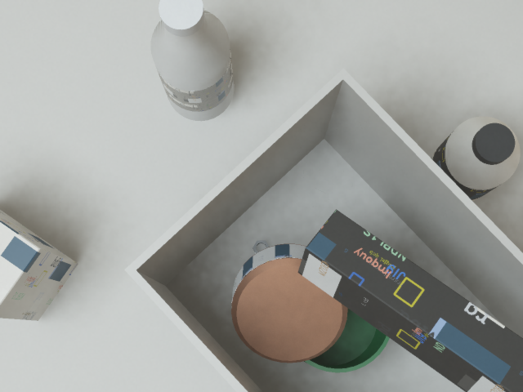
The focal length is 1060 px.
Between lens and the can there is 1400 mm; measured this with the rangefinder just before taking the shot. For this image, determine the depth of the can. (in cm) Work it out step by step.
Depth = 140.0 cm (as stated)
No estimate is needed, so the answer is 140.0 cm.
